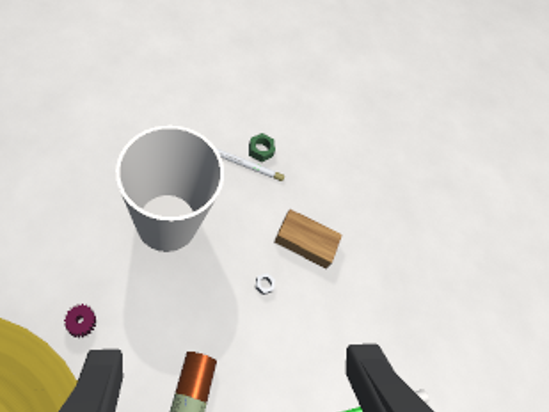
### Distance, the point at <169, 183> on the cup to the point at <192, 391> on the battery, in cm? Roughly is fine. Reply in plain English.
Roughly 18 cm in a straight line.

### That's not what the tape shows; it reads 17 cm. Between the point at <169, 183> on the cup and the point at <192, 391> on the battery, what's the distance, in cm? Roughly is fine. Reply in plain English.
You said it's 17 cm.

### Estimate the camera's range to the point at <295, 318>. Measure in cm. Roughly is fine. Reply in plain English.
43 cm from the camera.

